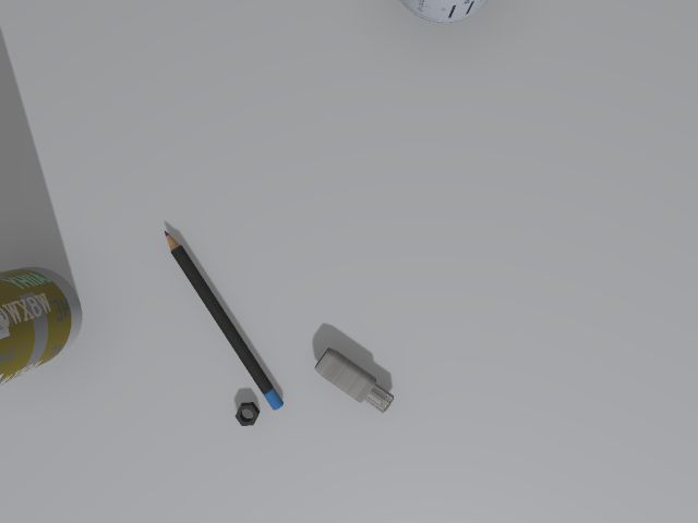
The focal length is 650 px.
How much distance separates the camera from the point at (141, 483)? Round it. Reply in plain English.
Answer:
It's about 42 cm away.
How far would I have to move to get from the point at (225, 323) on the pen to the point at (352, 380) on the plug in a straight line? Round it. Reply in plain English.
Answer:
I get 9 cm.
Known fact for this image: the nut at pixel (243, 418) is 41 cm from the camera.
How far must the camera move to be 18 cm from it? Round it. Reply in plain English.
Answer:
That would be 23 cm.
